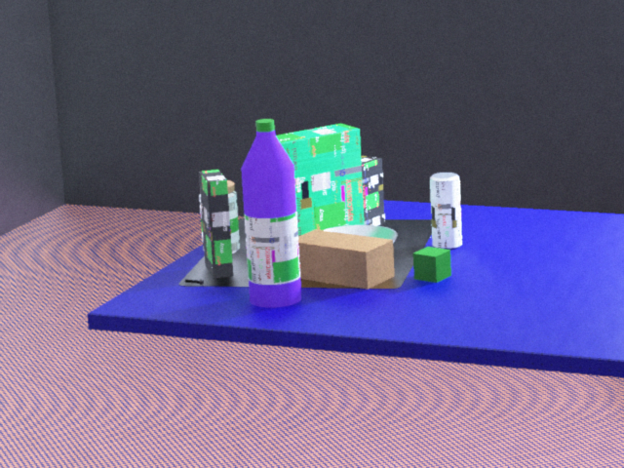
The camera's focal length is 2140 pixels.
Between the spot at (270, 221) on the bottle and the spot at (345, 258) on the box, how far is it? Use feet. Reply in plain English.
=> It's about 0.6 feet.
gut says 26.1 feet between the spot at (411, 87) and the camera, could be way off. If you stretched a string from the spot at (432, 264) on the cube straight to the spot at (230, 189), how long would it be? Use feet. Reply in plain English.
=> Roughly 1.4 feet in a straight line.
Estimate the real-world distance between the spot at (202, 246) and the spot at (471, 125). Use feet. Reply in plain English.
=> Around 11.2 feet, point to point.
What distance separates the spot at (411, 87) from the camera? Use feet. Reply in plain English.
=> Maybe 24.1 feet.
